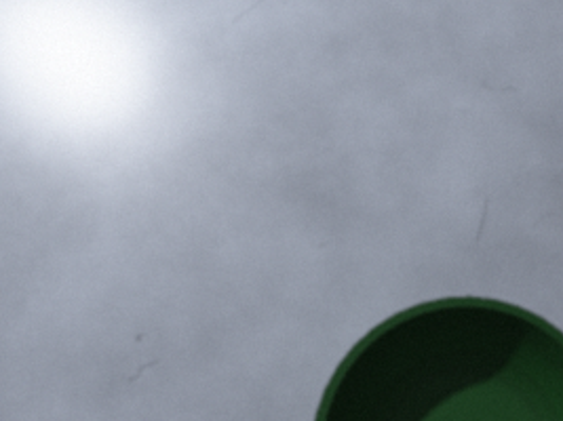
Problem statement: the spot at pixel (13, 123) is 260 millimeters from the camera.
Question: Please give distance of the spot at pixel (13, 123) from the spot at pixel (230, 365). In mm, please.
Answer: 93 millimeters.

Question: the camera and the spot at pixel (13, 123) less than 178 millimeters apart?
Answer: No.

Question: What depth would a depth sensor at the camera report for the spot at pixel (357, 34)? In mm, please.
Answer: 253 millimeters.

